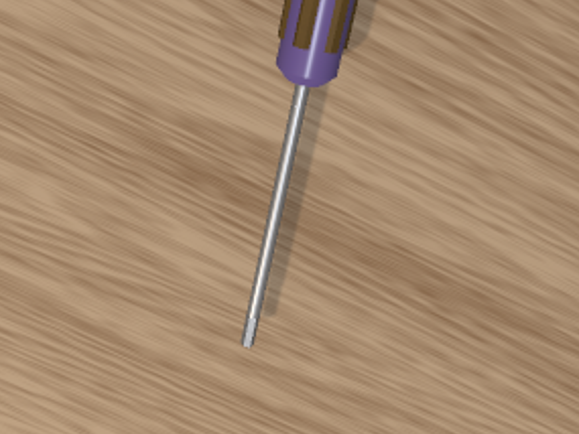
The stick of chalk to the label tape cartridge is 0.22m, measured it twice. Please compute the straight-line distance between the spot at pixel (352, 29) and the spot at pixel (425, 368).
0.104m
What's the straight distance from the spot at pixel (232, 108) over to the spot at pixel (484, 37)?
0.067m
